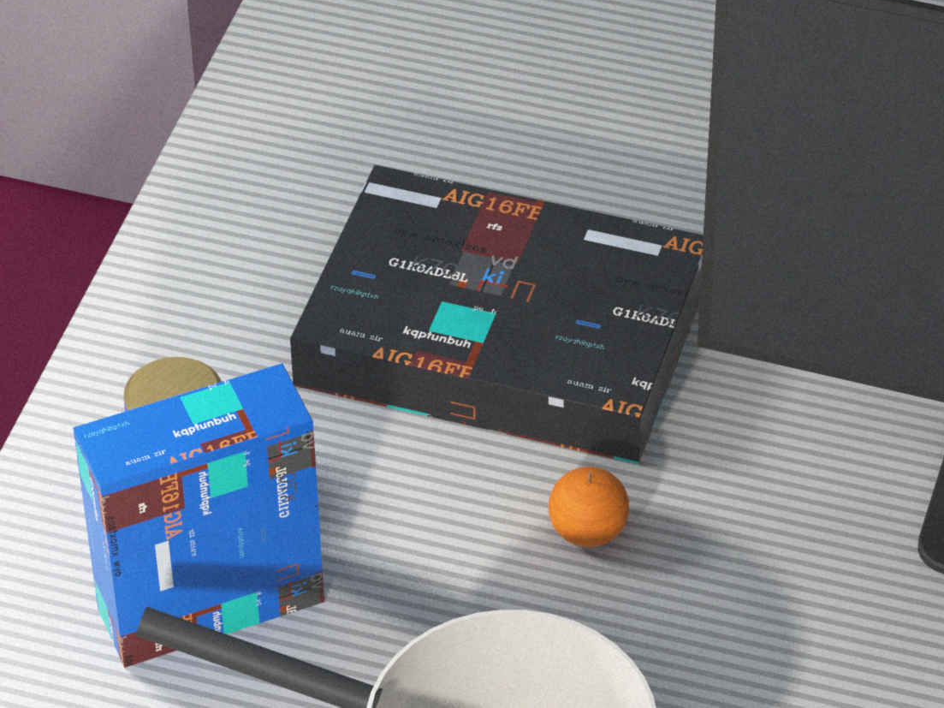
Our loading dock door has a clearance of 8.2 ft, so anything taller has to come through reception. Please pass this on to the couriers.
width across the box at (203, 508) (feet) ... 0.6
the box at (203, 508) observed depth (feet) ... 8.1
